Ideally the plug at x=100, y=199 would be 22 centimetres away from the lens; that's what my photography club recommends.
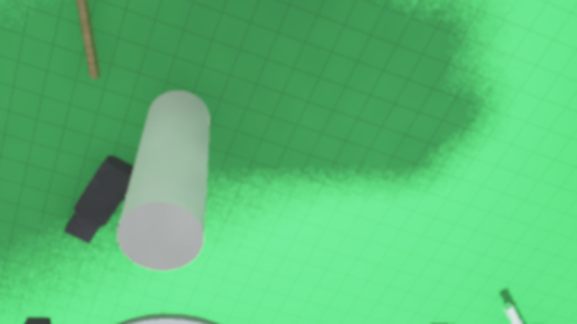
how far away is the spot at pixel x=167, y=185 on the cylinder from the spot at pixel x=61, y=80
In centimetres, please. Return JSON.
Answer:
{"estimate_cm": 8}
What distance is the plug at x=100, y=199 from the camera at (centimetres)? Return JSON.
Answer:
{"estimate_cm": 22.1}
